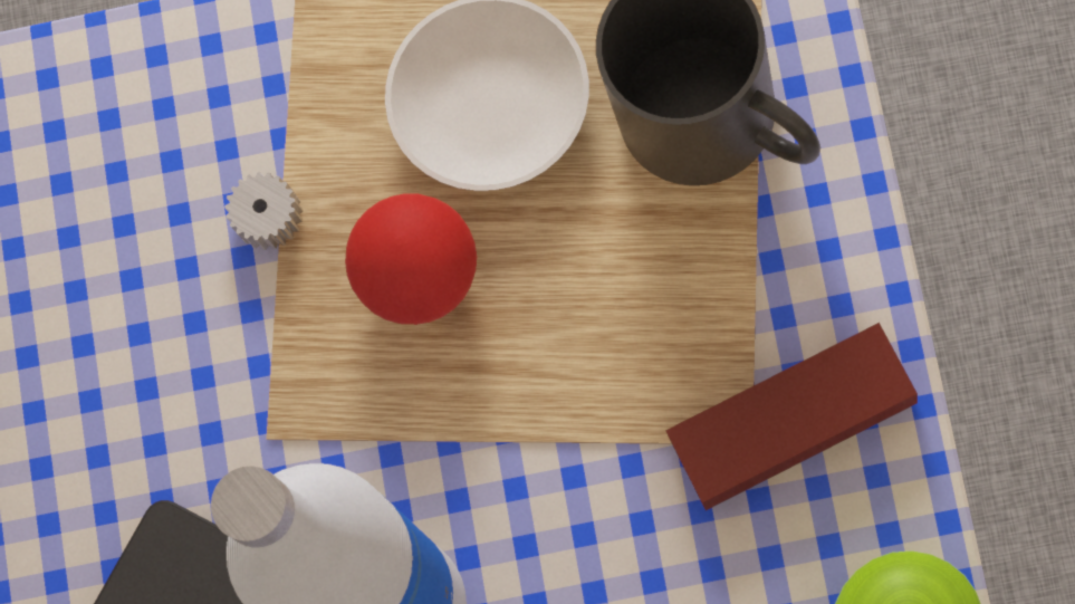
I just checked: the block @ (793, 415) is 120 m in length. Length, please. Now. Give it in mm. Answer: I think there's been a mix-up: it looks like 120 millimetres, not 120 m.
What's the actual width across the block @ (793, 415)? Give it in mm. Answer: Somewhere near 44 millimetres.
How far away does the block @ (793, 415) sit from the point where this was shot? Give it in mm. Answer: Depth: 1323 millimetres.
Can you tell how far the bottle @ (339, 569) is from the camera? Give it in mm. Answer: That's 1128 millimetres.
